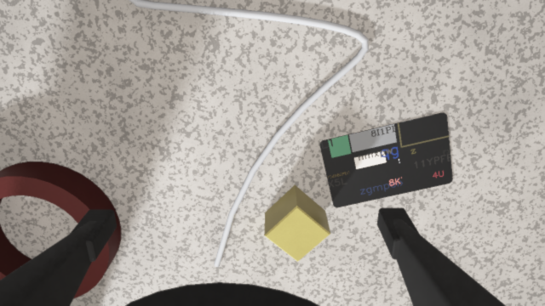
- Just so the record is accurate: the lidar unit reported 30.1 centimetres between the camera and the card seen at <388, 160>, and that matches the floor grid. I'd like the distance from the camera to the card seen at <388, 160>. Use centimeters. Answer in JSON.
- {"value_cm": 30.1}
